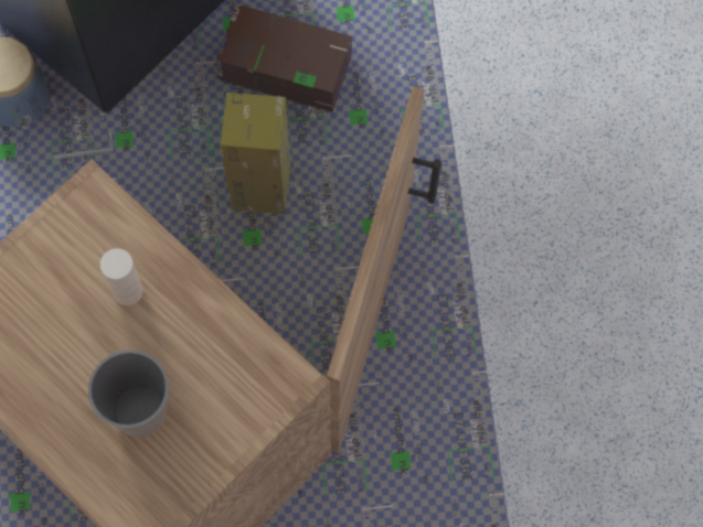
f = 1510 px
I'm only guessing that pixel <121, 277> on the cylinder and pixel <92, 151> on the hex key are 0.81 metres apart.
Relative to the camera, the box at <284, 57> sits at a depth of 2 metres.
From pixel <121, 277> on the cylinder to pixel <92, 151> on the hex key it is 0.56 metres.
